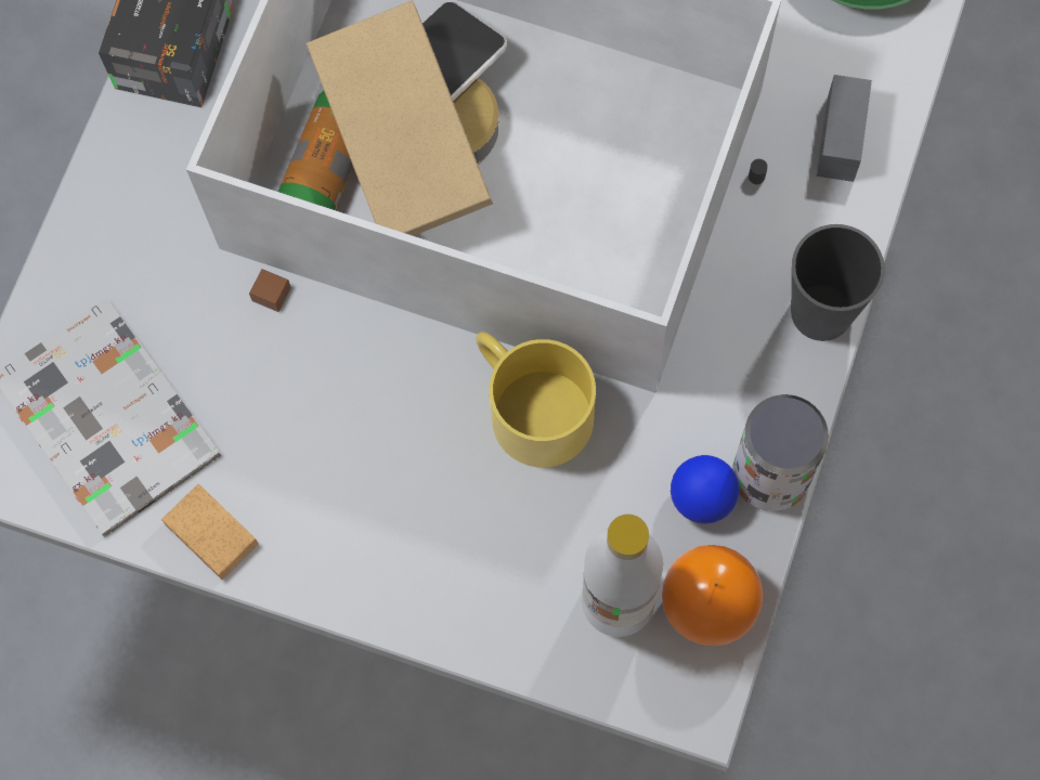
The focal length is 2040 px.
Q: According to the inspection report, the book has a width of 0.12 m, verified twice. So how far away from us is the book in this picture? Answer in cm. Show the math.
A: Actual span = 12.0 cm (given)
Opposite edges: (48, 456), (163, 375)
Apparent span = √((163 − 48)² + (456 − 375)²) = 141 px
Depth = focal length × actual span / apparent span = 2040 × 12.0 / 141 = 173.6 cm
